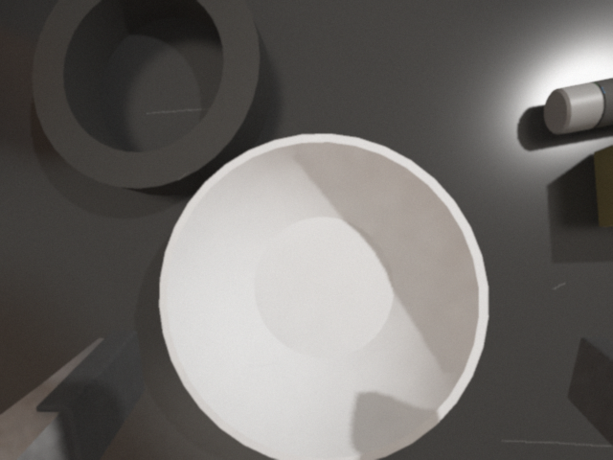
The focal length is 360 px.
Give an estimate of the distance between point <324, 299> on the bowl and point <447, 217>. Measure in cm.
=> 6.6 cm
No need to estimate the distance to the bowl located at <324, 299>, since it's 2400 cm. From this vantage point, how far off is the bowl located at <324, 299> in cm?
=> 2400 cm can't be right. It looks like about 16.5 cm.
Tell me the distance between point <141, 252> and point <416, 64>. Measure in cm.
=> 16 cm
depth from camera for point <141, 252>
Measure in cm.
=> 18.2 cm
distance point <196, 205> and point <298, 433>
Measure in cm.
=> 9.6 cm
